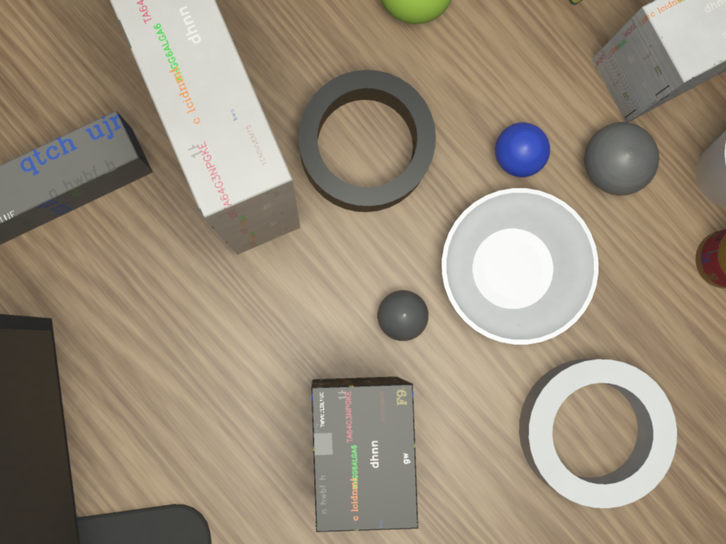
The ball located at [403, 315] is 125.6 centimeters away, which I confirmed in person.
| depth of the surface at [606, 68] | 129.4 centimeters. |
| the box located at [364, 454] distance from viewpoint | 107.8 centimeters. |
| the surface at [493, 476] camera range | 130.2 centimeters. |
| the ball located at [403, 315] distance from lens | 125.6 centimeters. |
